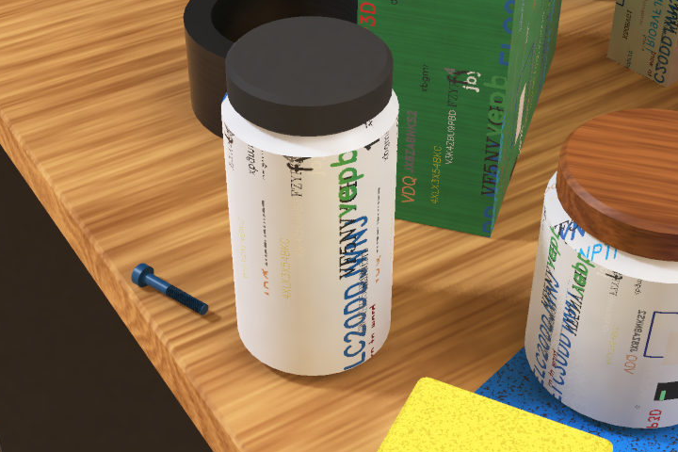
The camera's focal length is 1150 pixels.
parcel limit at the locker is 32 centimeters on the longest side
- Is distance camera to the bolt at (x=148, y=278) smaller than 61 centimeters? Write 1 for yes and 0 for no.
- 1
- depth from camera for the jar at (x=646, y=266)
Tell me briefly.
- 37 centimeters.
